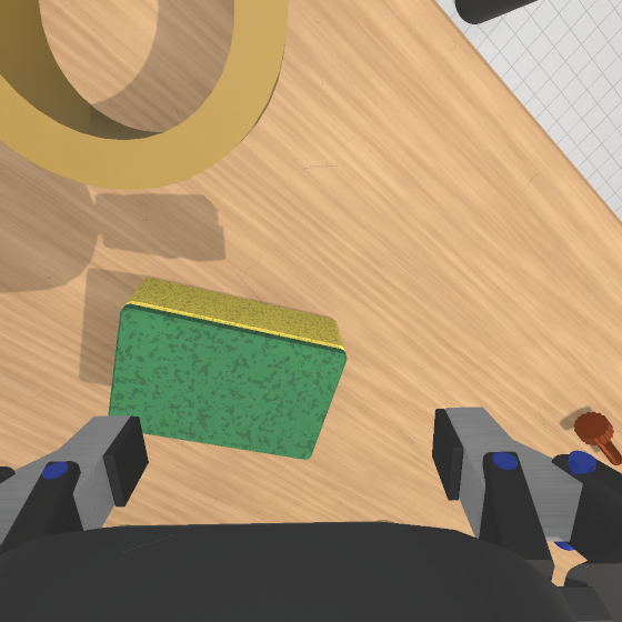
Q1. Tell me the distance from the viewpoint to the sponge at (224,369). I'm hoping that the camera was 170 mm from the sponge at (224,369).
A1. 190 mm

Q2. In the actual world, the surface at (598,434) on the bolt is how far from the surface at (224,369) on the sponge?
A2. 220 mm

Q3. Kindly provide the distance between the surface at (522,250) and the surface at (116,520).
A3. 290 mm

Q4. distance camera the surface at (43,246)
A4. 198 mm

